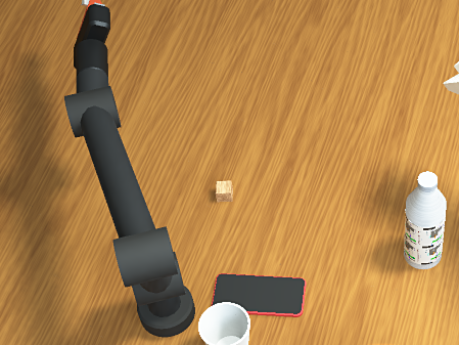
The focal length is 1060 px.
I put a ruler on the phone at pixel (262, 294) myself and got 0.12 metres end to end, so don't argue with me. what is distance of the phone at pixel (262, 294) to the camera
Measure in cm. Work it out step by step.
Actual span = 12.0 cm (from the question)
Opposite edges: (214, 292), (304, 297)
Span in pixels = √((304 - 214)² + (297 - 292)²) = 90 px
Depth = focal length · actual span / span in pixels = 1060 · 12.0 / 90 = 141.3 cm
